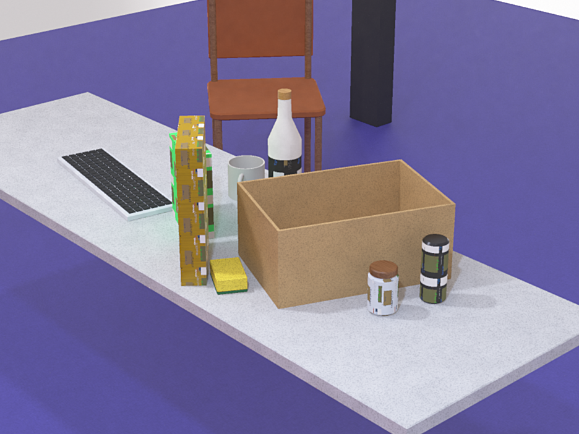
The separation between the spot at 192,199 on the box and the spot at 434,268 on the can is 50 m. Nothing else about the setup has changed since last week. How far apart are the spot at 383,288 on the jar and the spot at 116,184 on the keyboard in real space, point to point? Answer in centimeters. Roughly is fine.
~87 cm
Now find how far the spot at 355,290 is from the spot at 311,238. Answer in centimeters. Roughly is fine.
~16 cm
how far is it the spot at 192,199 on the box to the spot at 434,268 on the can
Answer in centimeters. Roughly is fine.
Roughly 50 cm. The 50 m figure must have the wrong number or unit.
